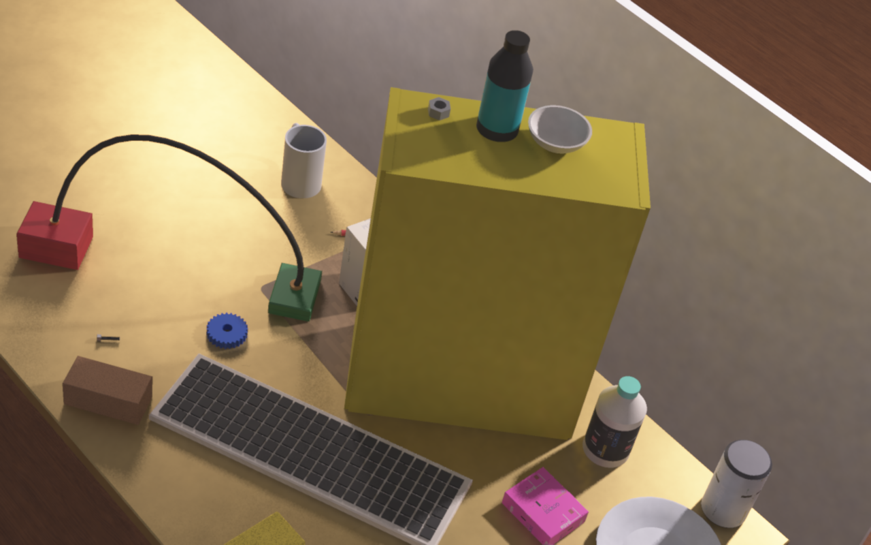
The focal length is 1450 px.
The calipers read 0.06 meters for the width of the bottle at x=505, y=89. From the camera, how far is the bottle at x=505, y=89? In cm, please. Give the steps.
True size = 6.0 cm (your figure)
Opposite edges: (485, 81), (528, 90)
Size in pixels = sqrt((528 - 485)^2 + (90 - 81)^2) = 44 px
Distance = focal length * true size / size in pixels = 1450 * 6.0 / 44 = 197.7 cm
